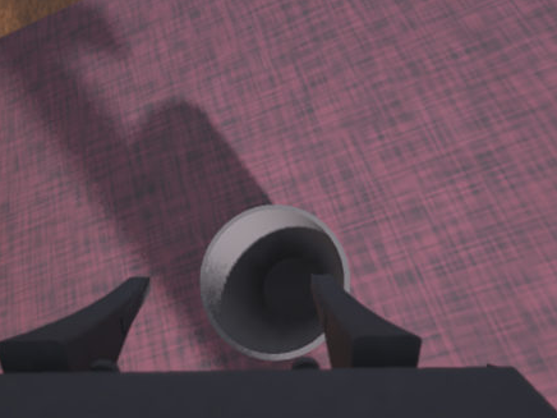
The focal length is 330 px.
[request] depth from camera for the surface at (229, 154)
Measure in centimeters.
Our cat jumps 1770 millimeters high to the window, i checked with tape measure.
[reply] 34.1
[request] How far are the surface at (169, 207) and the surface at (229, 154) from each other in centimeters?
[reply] 8.4
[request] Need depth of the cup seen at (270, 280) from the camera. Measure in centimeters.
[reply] 29.1
